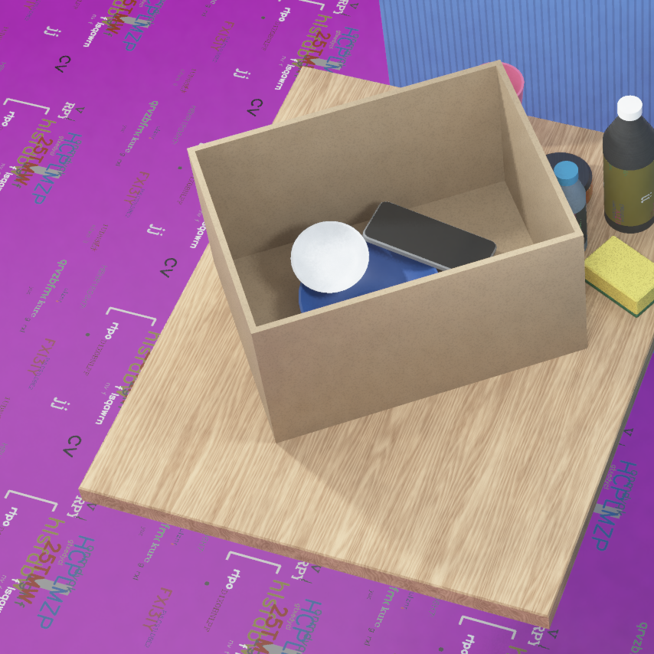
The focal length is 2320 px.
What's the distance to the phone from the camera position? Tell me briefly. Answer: Somewhere near 2.9 m.
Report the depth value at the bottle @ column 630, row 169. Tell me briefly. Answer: I'd say 2.86 m.
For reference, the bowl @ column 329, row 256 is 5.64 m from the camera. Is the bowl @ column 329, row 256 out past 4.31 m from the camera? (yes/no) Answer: yes
